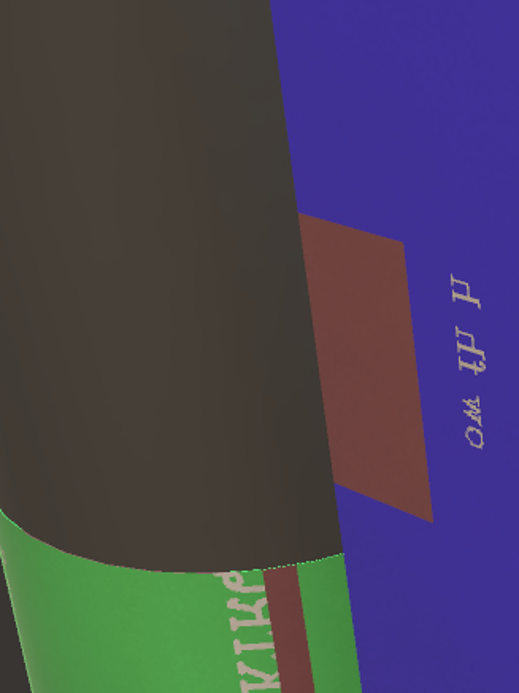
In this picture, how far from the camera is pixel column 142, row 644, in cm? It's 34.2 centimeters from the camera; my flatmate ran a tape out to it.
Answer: 34.2 centimeters
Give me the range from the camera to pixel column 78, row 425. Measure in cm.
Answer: 32.4 centimeters
